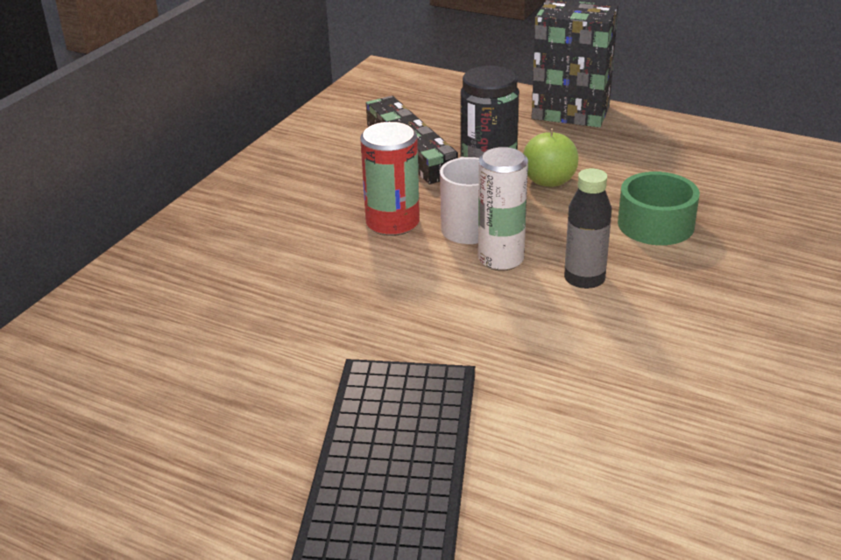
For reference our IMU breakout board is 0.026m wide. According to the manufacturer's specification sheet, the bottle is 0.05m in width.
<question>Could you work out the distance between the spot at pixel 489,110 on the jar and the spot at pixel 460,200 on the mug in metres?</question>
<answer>0.143</answer>
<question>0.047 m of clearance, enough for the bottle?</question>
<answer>no</answer>
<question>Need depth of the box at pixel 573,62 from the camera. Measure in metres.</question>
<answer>1.636</answer>
